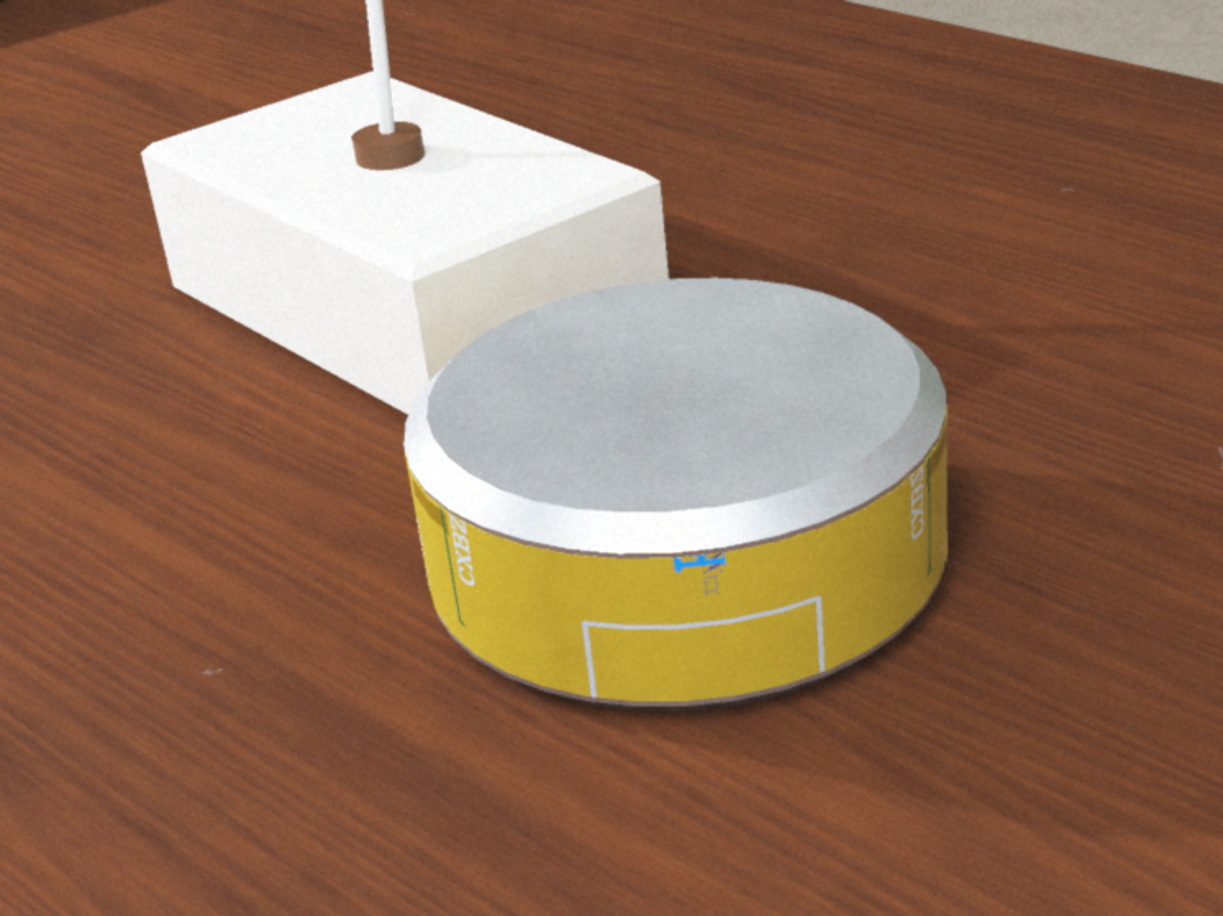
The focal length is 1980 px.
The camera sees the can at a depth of 0.282 m.
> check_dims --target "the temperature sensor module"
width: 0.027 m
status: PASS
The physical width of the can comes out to 0.081 m.
